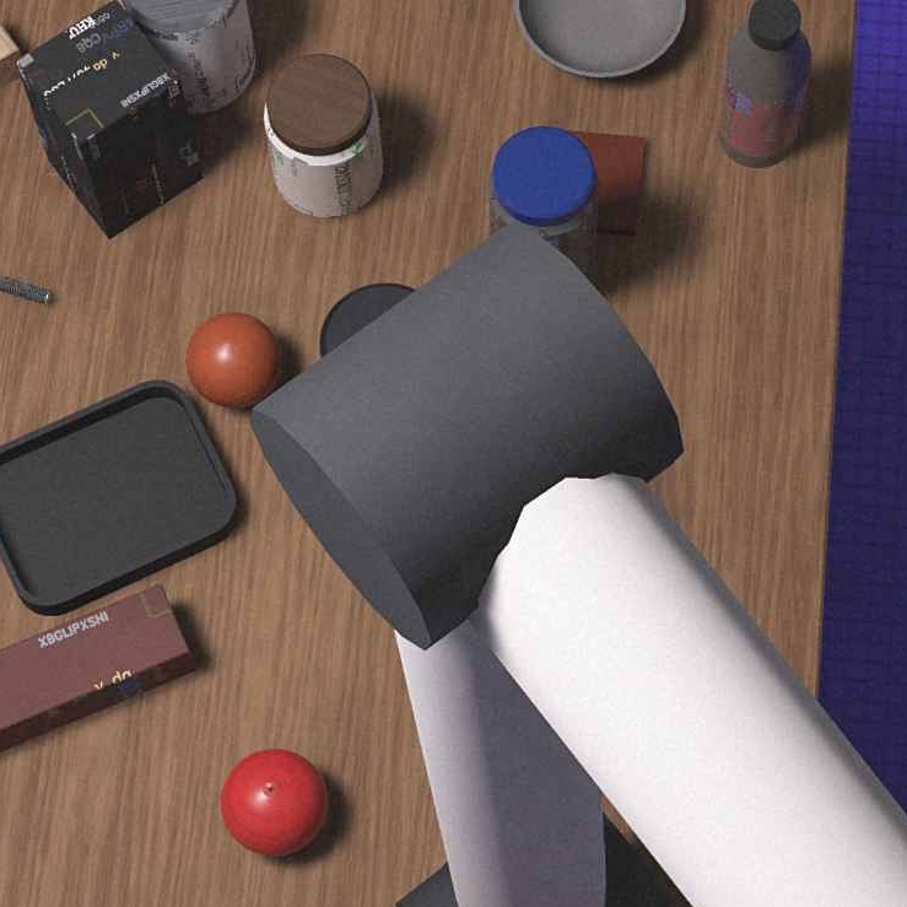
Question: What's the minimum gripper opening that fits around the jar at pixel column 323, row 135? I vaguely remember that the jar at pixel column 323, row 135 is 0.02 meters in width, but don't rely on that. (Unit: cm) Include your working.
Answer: Depth ≈ 175.0 cm
Endpoints: (269, 144), (378, 126)
Apparent size = sqrt((378 - 269)^2 + (144 - 126)^2) = 110 px
Focal length ≈ 2970 px
Real size = depth * apparent size / focal length = 175.0 * 110 / 2970 = 6.5 cm
